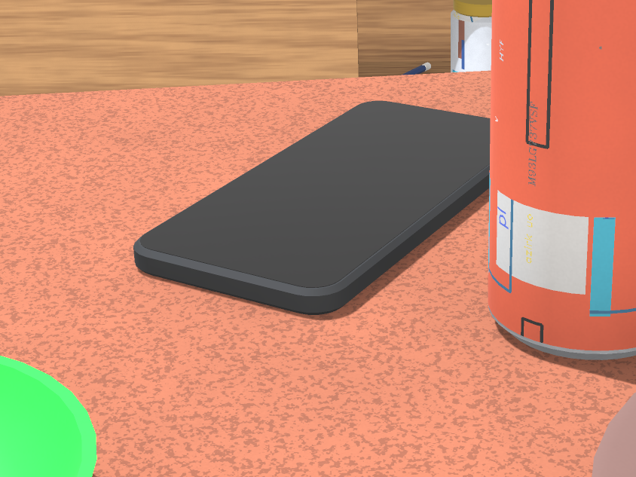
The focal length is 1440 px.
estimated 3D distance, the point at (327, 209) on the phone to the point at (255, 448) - 0.12 m
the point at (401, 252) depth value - 0.42 m
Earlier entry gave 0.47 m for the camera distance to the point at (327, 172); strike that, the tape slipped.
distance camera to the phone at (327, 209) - 0.439 m
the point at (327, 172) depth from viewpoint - 0.465 m
